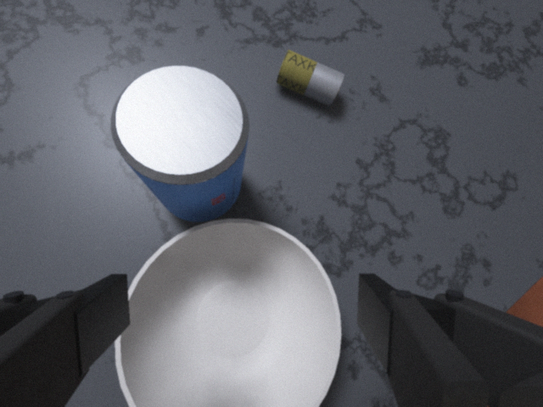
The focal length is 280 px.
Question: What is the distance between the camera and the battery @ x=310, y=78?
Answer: 27 cm.

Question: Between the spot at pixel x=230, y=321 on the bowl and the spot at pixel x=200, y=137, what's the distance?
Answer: I get 15.2 cm.

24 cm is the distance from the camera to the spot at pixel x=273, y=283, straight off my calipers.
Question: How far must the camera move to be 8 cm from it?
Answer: That comes to 16 cm.

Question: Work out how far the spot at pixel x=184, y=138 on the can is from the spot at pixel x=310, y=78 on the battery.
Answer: I get 17.5 cm.

